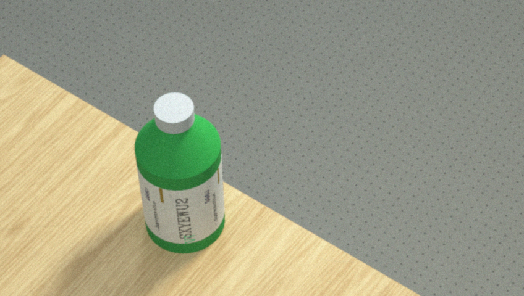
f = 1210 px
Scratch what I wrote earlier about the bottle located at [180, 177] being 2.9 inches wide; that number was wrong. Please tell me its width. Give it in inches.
About 2.6 inches.
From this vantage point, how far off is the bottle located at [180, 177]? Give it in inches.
About 36.4 inches.
